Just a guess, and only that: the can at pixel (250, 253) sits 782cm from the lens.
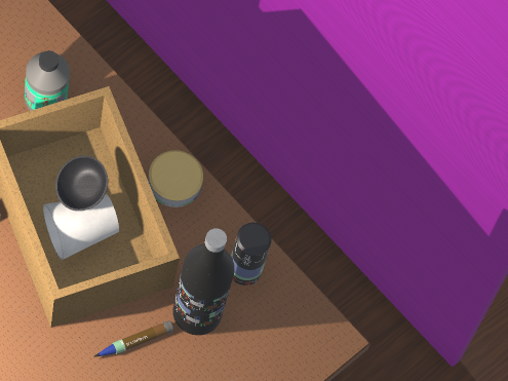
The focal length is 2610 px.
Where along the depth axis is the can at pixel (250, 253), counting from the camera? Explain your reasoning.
Actual size ~ 4.9 cm
Endpoints: (233, 249), (265, 258)
Apparent size = sqrt((265 - 233)**2 + (258 - 249)**2) = 33 px
Depth = focal length * actual size / apparent size = 2610 * 4.9 / 33 = 387.5 cm
